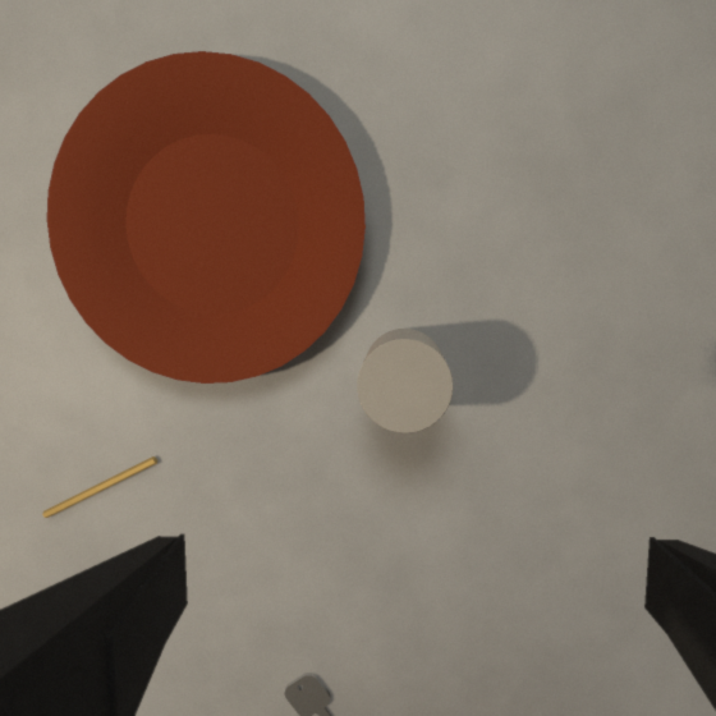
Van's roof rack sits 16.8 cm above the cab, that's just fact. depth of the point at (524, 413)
35.1 cm
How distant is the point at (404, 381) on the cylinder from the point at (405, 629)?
18.2 cm
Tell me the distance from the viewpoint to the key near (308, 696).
38.1 cm
